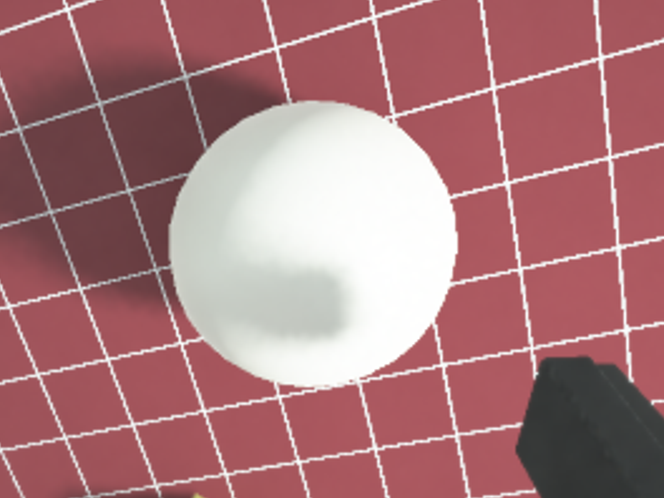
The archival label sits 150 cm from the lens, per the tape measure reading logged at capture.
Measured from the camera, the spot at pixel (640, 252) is 19 cm away.
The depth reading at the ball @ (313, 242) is 12.9 cm.
